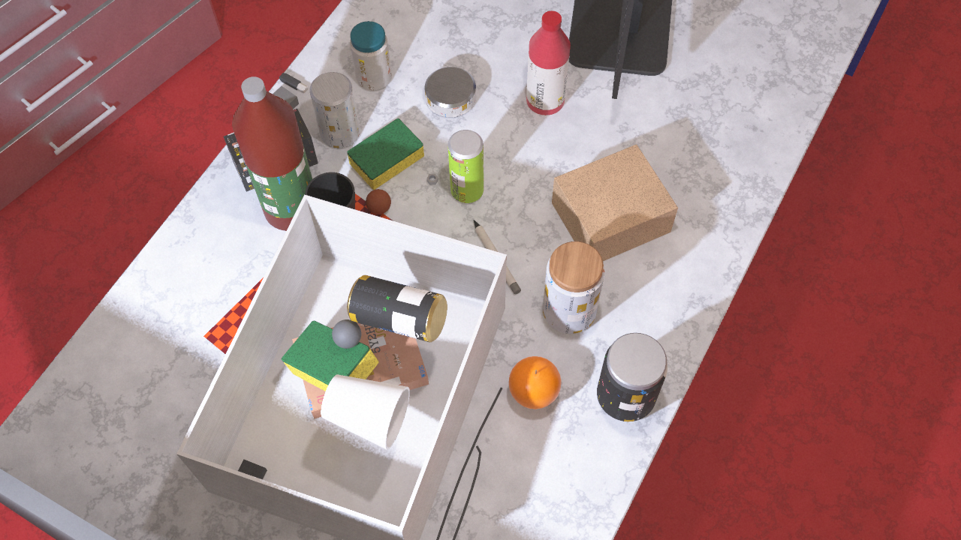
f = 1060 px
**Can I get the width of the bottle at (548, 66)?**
0.2 feet

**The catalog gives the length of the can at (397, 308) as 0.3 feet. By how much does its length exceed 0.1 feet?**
0.2 feet

